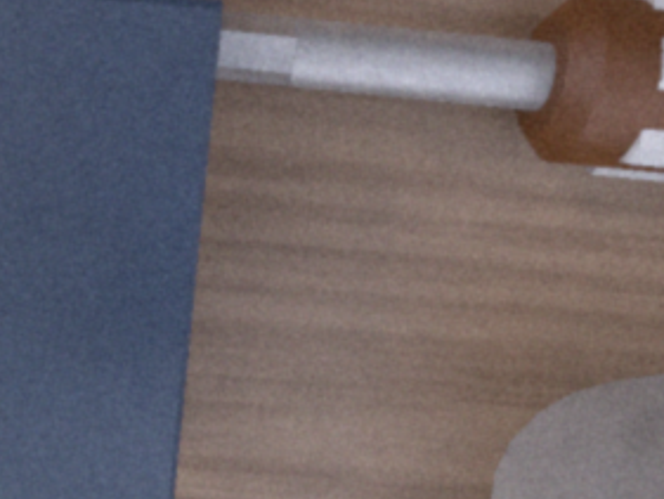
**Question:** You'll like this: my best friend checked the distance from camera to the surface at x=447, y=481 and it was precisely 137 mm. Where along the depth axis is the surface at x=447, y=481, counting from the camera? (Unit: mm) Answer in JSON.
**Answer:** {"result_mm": 137}

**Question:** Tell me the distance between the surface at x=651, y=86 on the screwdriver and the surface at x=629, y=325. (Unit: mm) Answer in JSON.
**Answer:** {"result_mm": 42}

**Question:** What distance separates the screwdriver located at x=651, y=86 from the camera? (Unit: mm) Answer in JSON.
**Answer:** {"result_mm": 102}

